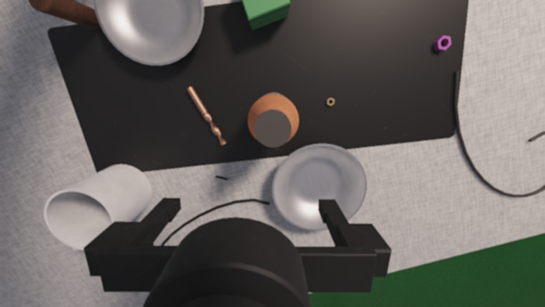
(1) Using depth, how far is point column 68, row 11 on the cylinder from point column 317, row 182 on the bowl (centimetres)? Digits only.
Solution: 37.3
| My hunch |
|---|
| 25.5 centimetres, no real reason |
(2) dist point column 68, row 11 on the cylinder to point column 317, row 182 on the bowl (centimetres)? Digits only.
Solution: 37.3
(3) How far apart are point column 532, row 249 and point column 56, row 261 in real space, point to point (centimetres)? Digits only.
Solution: 229.4
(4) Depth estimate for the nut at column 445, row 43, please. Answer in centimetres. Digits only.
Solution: 30.2
